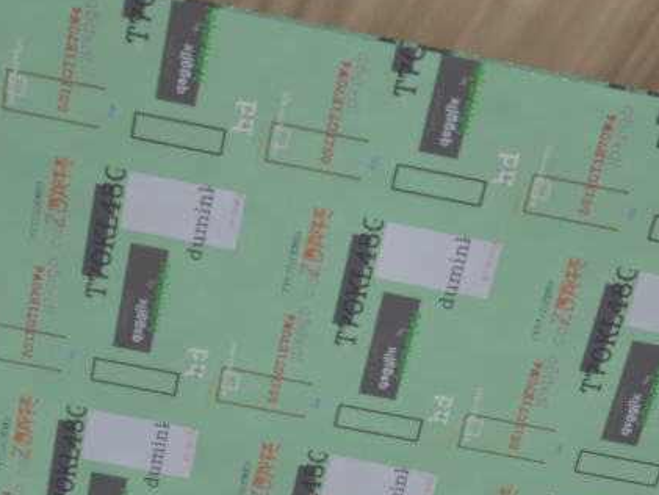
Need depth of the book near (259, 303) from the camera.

195 millimeters or so.

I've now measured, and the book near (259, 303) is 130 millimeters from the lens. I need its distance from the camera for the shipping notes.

130 millimeters, as you mentioned.

